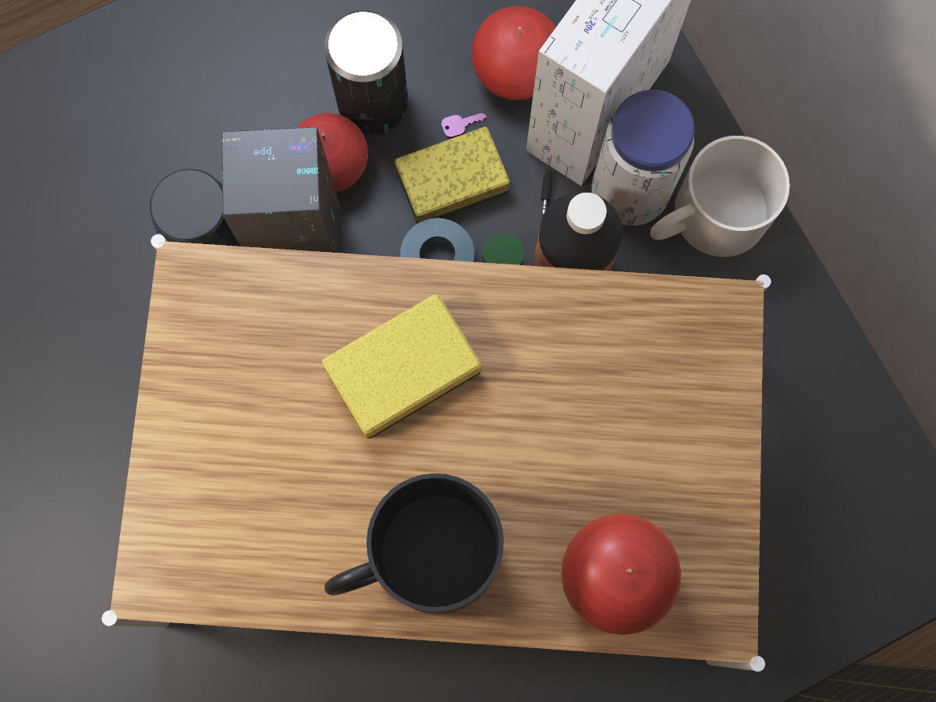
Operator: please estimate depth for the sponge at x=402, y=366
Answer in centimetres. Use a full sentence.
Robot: The depth at the sponge at x=402, y=366 is 91.2cm.
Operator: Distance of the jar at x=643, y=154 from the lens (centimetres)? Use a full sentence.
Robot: The distance from the camera to the jar at x=643, y=154 is 100.1cm.
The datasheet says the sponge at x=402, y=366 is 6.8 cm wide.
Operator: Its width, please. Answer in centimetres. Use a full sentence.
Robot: For the sponge at x=402, y=366, the width is 6.8cm.
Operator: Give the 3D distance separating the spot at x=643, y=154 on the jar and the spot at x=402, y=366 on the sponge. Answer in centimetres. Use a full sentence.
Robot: The distance from the spot at x=643, y=154 on the jar to the spot at x=402, y=366 on the sponge is 27cm.
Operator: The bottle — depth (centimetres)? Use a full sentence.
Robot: The camera sees the bottle at a depth of 99.3cm.
